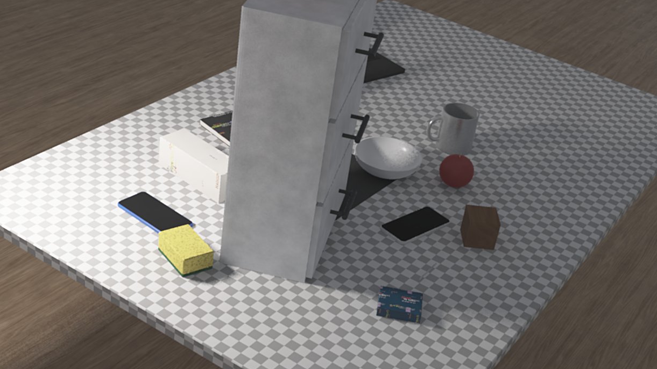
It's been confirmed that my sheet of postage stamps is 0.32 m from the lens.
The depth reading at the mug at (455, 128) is 2.28 m.
